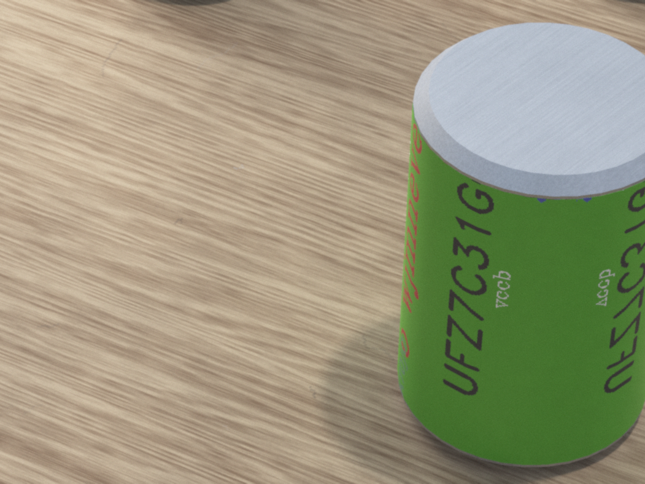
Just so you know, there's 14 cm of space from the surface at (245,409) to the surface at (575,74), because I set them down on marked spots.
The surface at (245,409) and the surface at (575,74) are 14 cm apart.
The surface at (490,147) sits 68 cm from the camera.
